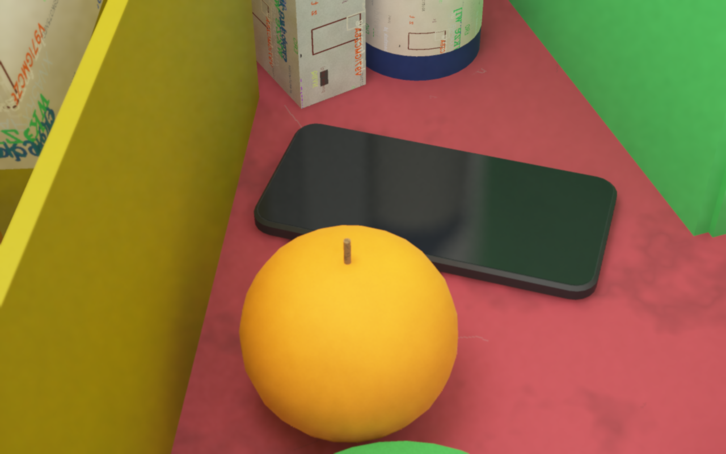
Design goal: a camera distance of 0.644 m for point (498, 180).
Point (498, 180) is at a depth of 0.53 m.
